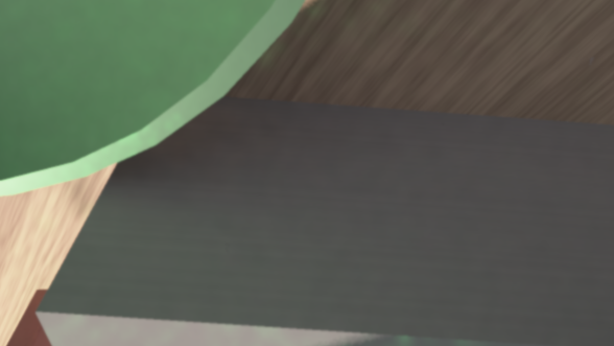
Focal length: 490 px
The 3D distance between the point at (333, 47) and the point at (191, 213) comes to 0.042 m.
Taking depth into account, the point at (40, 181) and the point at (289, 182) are 0.039 m apart.
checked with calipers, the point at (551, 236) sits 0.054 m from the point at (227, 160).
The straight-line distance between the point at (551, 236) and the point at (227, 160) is 0.054 m.
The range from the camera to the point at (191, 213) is 0.075 m.
